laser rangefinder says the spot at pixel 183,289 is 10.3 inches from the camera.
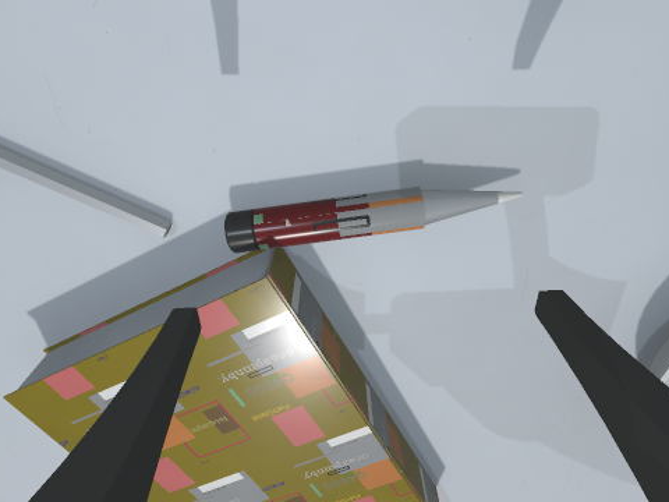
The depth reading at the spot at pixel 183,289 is 10.3 inches.
